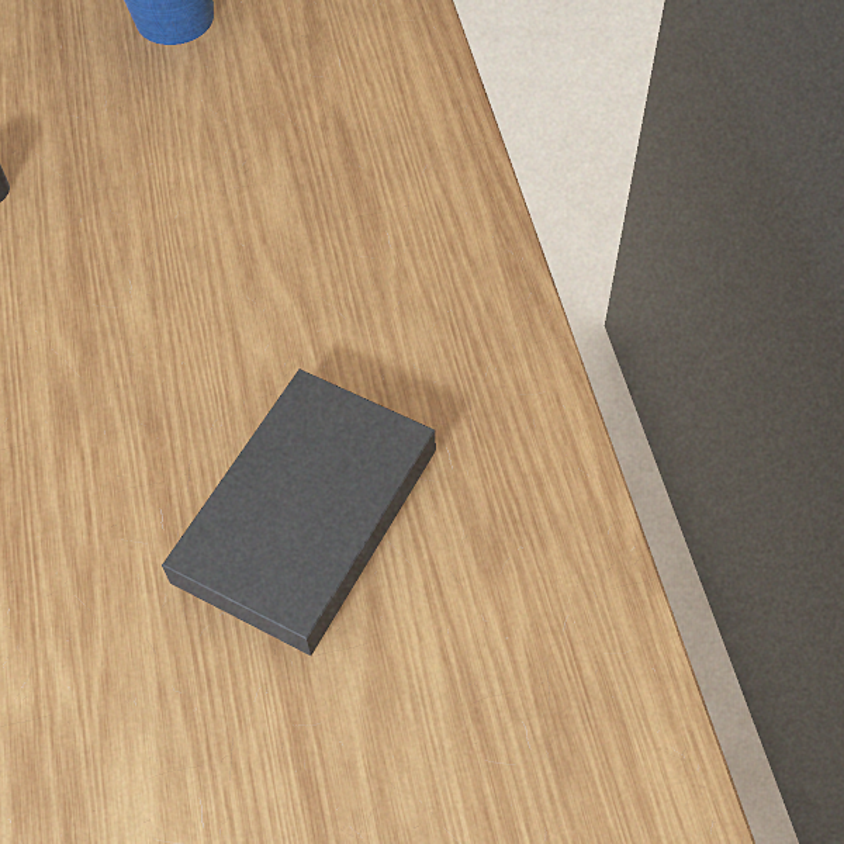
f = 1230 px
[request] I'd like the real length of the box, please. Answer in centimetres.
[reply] Maybe 14.3 centimeters.
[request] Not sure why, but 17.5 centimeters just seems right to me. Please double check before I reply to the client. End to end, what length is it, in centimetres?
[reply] That's around 14.3 centimeters.
